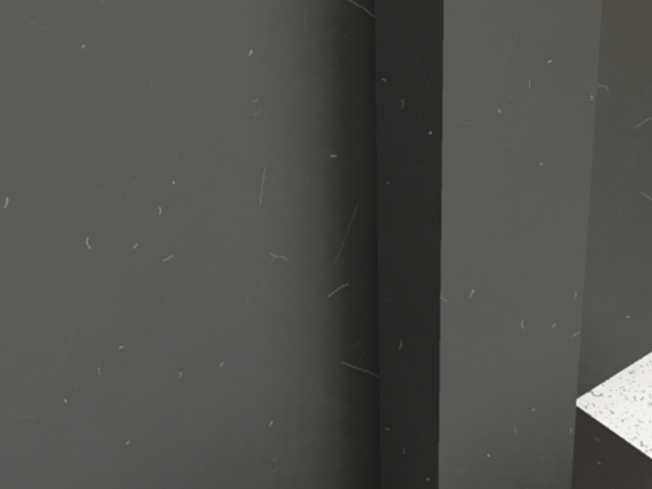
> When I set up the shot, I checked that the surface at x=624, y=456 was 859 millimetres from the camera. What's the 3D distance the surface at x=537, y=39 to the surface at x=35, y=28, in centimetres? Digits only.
15.7
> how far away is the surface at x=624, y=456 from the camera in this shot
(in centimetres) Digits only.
85.9
